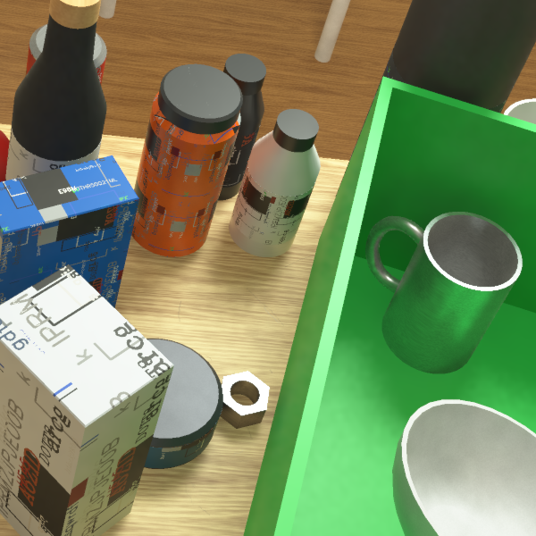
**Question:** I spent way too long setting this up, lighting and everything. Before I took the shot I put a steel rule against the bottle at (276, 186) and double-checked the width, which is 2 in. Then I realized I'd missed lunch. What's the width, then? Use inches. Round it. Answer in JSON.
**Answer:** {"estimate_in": 2}

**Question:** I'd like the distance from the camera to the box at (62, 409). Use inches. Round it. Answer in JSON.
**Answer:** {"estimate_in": 27}

